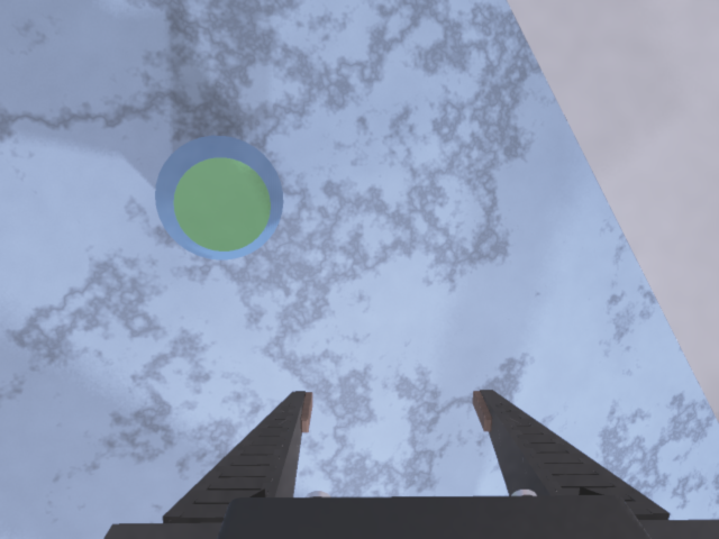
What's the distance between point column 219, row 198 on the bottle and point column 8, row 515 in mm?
255 millimeters
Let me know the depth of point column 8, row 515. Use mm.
275 millimeters
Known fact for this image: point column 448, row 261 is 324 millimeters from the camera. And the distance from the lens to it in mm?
324 millimeters
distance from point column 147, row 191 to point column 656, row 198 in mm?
1499 millimeters
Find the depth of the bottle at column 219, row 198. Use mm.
154 millimeters
